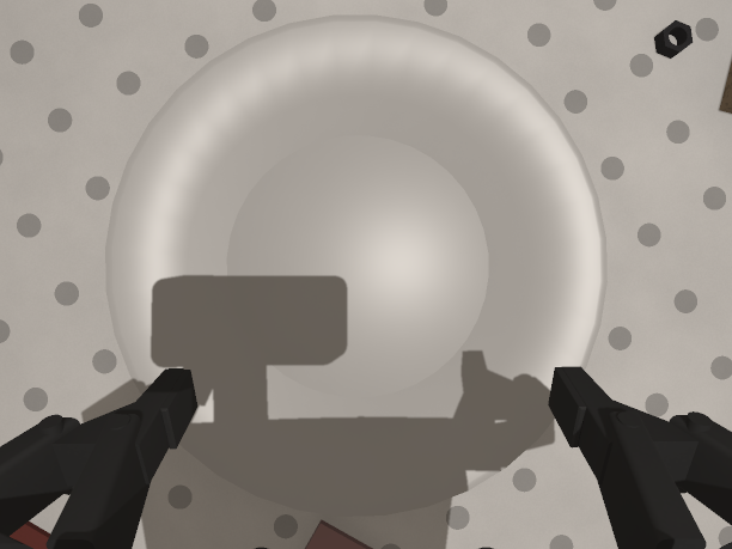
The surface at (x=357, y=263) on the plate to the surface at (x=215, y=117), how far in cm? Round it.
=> 9 cm
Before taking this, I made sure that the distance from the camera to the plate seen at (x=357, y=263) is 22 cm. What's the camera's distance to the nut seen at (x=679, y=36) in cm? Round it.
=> 23 cm
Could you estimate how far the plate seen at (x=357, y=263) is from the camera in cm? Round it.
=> 22 cm
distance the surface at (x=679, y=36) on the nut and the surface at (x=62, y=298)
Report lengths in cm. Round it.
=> 32 cm
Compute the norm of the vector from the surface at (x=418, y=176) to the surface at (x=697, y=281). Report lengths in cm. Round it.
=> 14 cm
